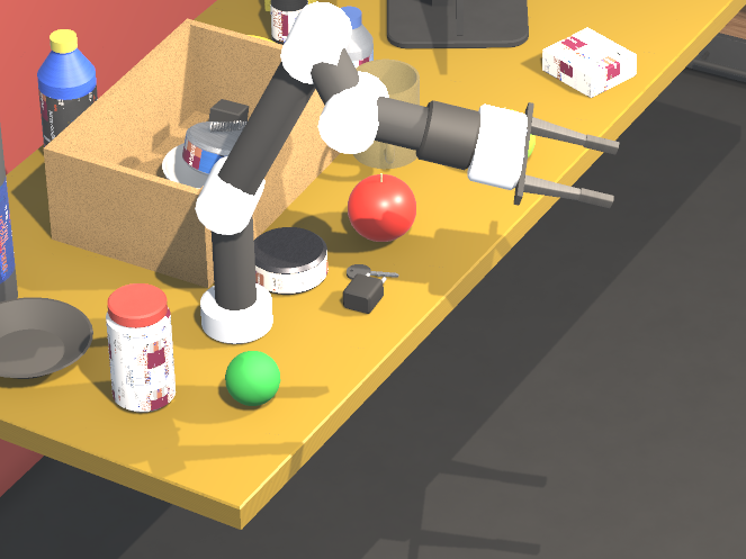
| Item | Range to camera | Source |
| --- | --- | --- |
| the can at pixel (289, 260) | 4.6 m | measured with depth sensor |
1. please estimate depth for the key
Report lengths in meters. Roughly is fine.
4.6 m
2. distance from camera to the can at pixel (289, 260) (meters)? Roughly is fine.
4.6 m
